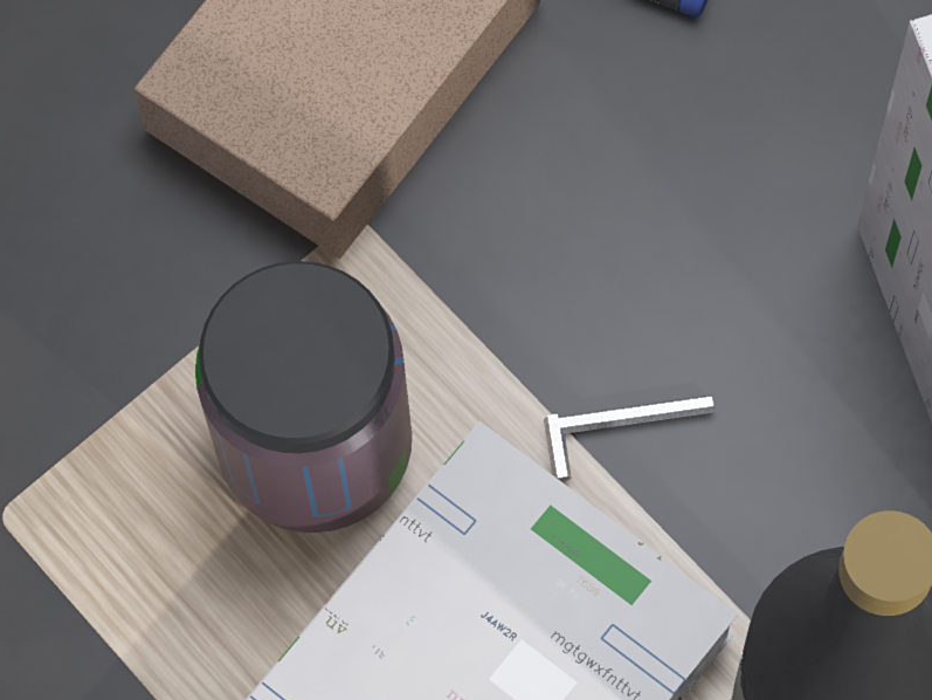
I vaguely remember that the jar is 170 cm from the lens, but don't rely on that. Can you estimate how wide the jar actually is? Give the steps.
Distance from the camera ≈ 123.0 cm
Endpoints: (202, 408), (405, 385)
Size in pixels = sqrt((405 - 202)^2 + (408 - 385)^2) = 204 px
Focal length ≈ 3090 px
Actual size = distance from the camera * size in pixels / focal length = 123.0 * 204 / 3090 = 8.1 cm
